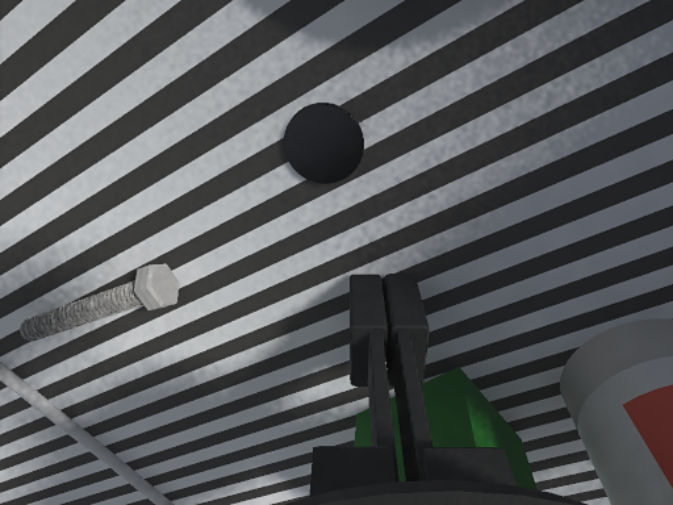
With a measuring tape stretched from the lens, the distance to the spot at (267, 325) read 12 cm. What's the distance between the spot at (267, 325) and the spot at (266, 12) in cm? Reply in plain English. A string stretched from the spot at (267, 325) to the spot at (266, 12) would measure 7.7 cm.
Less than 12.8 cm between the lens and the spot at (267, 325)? yes
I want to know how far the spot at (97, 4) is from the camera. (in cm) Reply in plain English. Measured from the camera, the spot at (97, 4) is 8.4 cm away.
